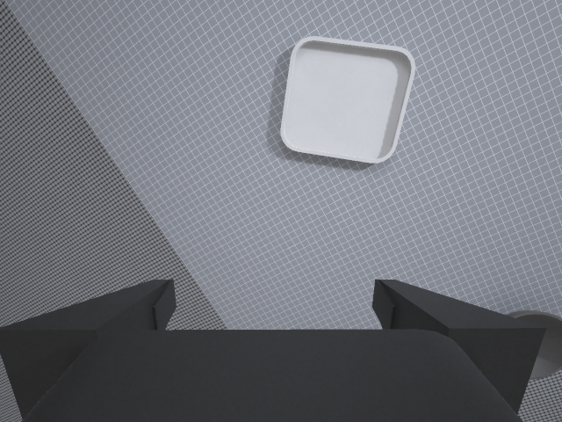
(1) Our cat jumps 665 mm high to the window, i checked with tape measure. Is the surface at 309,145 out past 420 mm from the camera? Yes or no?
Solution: No.
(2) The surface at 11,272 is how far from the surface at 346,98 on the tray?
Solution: 2089 mm.
